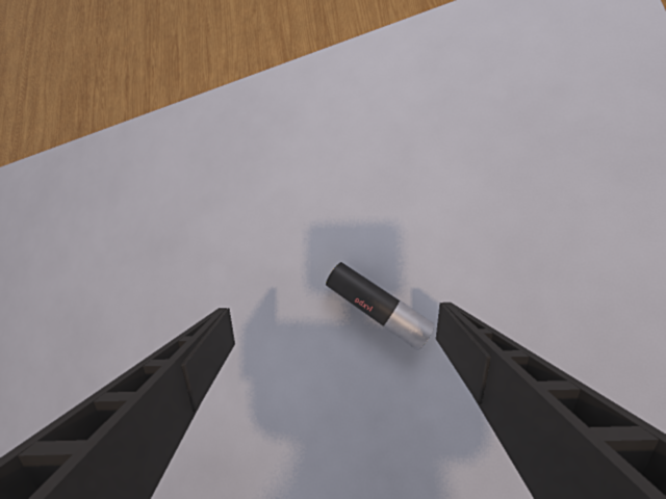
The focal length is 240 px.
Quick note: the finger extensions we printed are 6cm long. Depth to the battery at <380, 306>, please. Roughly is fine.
14cm.
